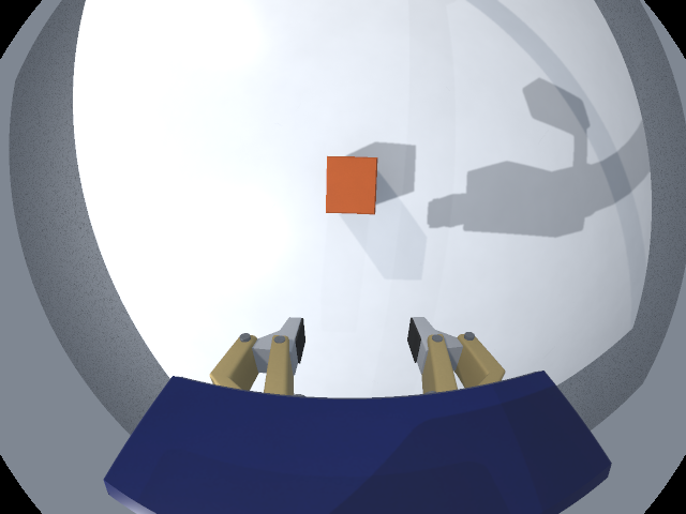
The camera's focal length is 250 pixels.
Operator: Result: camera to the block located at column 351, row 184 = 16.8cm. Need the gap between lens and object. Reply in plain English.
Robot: Measured from the camera, the block located at column 351, row 184 is 16.8cm away.
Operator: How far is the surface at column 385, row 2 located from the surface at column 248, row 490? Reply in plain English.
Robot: Between the surface at column 385, row 2 and the surface at column 248, row 490, the distance is 34cm.
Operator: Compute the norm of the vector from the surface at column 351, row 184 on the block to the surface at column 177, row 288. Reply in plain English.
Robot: Taking depth into account, the surface at column 351, row 184 on the block and the surface at column 177, row 288 are 25.7cm apart.
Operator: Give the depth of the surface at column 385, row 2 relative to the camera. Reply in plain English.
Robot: The scene depth at the surface at column 385, row 2 is 15.6cm.
